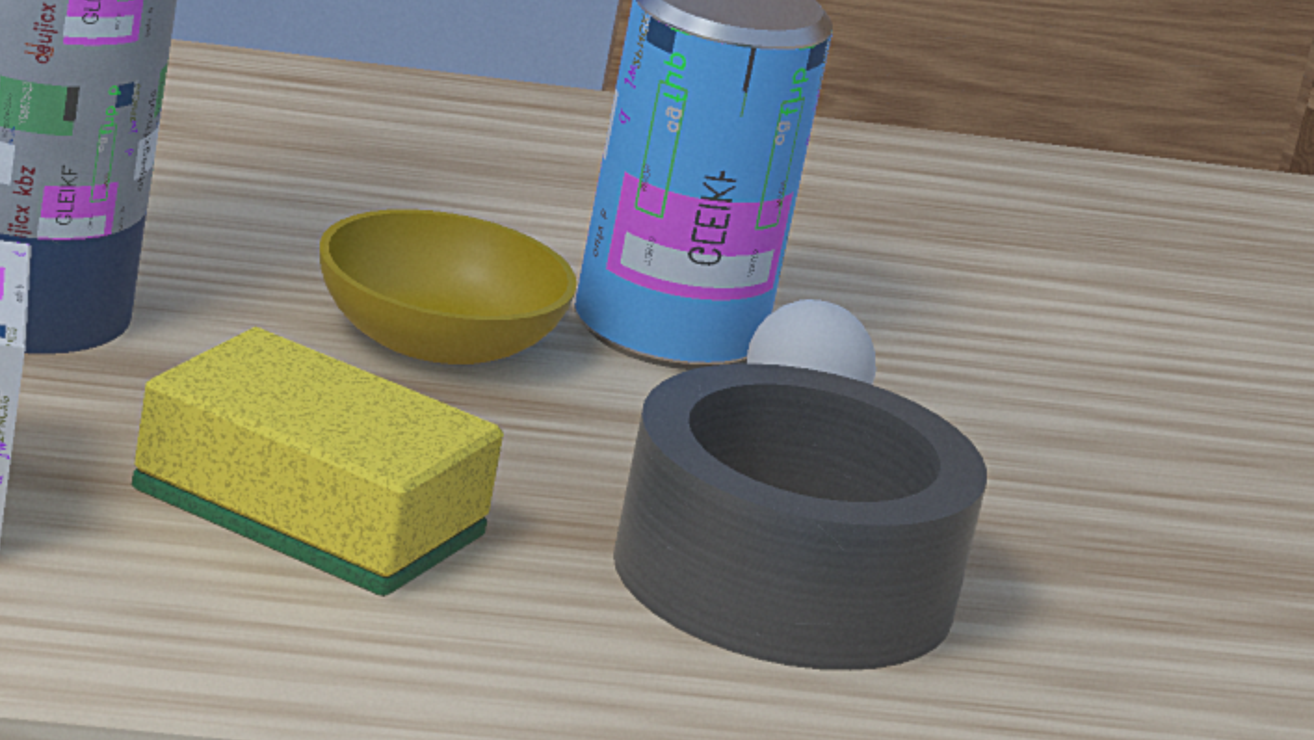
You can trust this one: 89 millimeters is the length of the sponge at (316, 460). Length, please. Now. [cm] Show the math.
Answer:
Physical size = 8.9 cm (given)
So the length is 8.9 cm.
